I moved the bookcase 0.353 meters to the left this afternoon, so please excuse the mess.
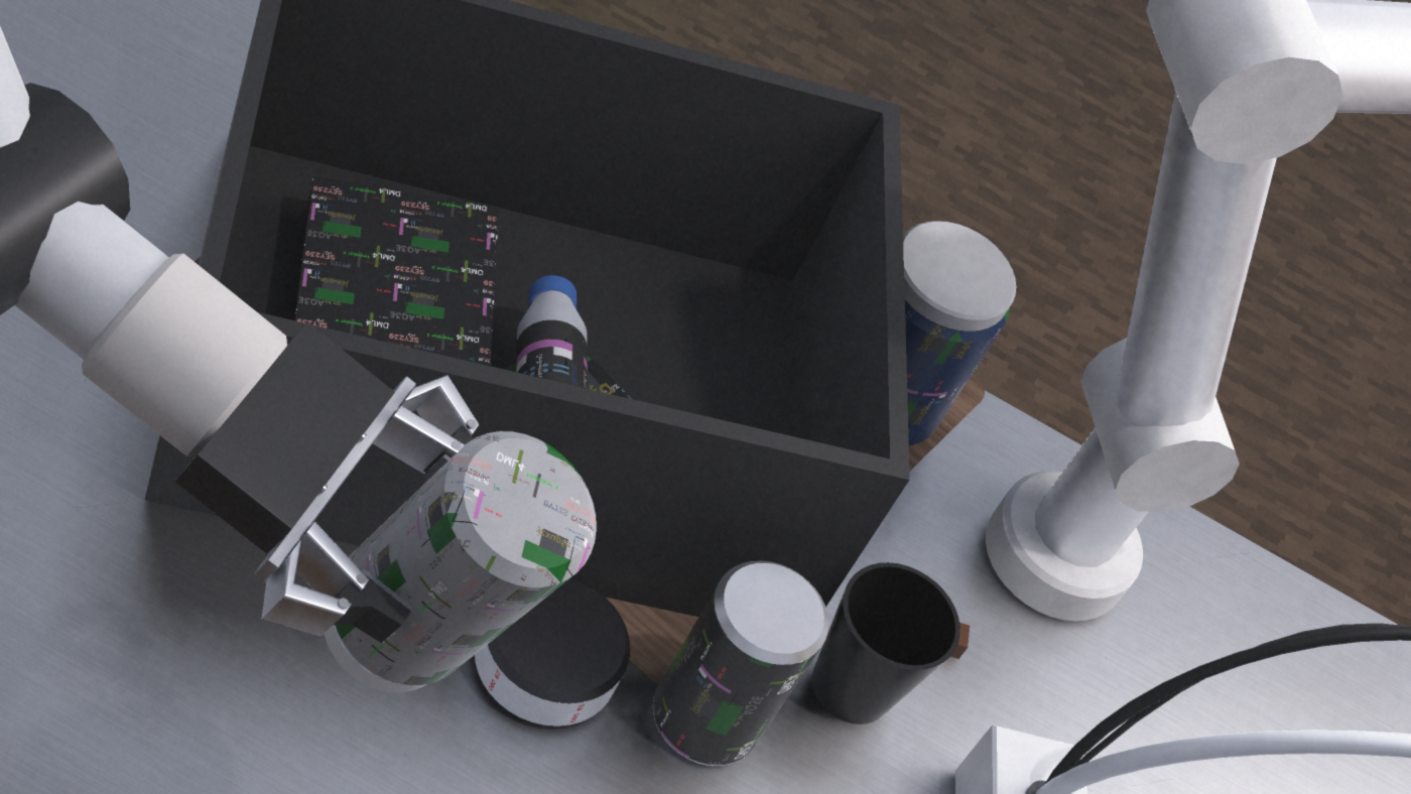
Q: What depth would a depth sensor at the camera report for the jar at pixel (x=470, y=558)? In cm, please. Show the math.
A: Physical span ≈ 7.0 cm
Edges: (401, 507), (512, 623)
Span in pixels = √((512 - 401)² + (623 - 507)²) = 161 px
Focal length ≈ 2370 px
Depth = focal length × physical span / span in pixels = 2370 × 7.0 / 161 = 103.0 cm
